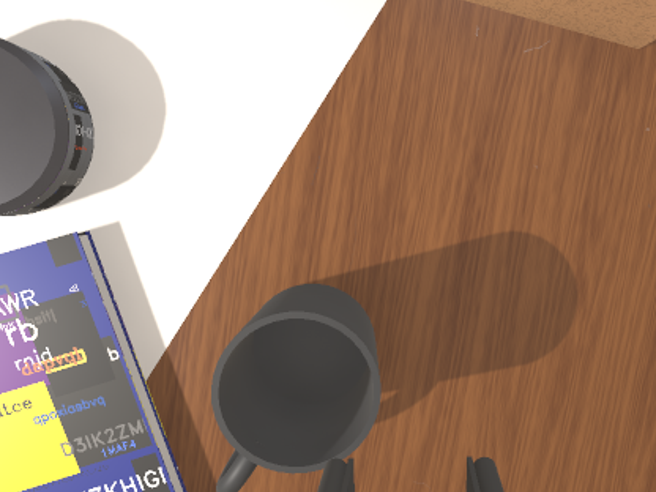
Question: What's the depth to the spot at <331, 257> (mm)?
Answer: 326 millimeters

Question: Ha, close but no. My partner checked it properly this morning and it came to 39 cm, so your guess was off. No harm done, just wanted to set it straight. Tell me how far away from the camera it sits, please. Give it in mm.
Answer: 390 millimeters

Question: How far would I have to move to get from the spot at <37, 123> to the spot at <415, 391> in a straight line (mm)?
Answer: 281 millimeters

